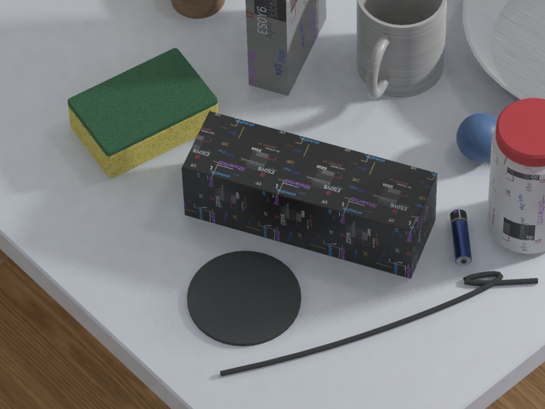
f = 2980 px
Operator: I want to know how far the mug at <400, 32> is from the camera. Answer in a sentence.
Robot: Its depth is about 8.4 feet.
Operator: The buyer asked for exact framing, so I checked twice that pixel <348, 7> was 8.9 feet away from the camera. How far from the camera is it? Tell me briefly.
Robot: Depth: 8.9 feet.
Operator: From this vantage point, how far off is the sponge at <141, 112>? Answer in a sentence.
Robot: The depth is 8.5 feet.
